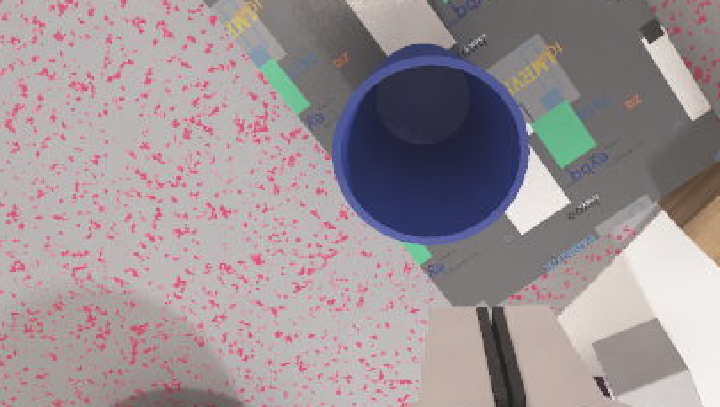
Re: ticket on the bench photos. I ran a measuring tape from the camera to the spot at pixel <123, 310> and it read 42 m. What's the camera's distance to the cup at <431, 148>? 35 centimeters
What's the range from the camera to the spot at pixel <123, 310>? 42 m can't be right. It looks like about 42.1 centimeters.
